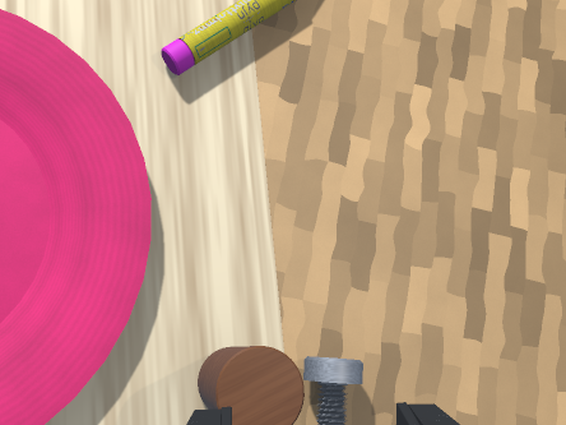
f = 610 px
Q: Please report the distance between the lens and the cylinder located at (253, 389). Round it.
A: 24 centimeters
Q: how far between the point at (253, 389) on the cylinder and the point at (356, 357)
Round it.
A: 11 centimeters
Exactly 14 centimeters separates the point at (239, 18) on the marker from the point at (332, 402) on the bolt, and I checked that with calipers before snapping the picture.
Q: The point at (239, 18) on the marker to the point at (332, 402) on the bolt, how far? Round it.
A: 14 centimeters
